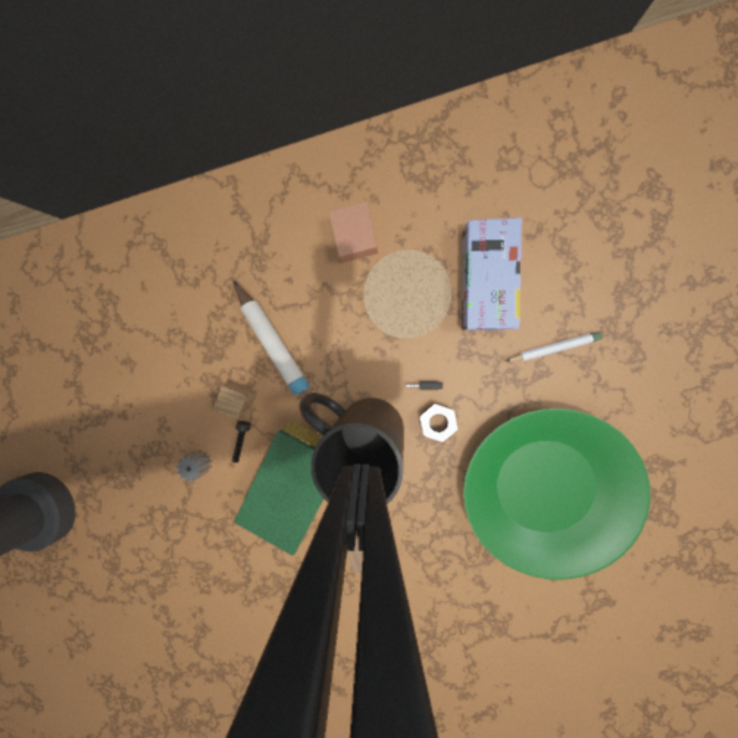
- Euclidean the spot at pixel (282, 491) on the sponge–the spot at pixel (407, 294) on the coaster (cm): 23.2
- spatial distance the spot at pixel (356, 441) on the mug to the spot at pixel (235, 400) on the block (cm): 13.1
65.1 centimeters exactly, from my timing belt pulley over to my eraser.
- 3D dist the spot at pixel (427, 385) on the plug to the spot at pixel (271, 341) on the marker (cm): 16.5
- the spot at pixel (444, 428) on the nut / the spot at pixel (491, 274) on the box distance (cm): 15.4
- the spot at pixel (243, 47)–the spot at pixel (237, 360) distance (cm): 43.6
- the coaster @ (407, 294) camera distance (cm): 29.5
